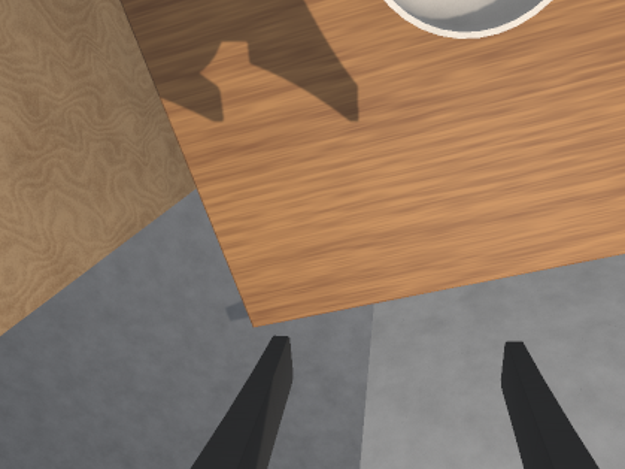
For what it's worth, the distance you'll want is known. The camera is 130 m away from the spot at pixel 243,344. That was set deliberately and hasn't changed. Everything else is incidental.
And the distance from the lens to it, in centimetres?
About 131.7 centimeters, going by the photo. Is 130 m a typo?
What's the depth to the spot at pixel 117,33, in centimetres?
Maybe 82.5 centimeters.
